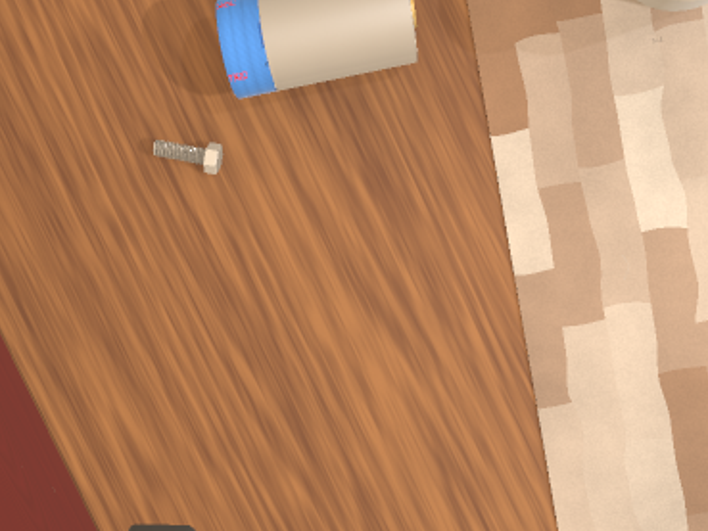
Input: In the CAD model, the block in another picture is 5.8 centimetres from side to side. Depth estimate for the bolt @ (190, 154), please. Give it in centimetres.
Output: It's 32.9 centimetres away.
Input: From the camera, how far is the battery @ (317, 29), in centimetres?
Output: It's 29.9 centimetres away.
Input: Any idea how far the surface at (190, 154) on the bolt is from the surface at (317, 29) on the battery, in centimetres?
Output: Estimated: 6.4 centimetres.
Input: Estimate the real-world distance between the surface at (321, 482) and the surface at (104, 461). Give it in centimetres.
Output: It comes to 8.3 centimetres.
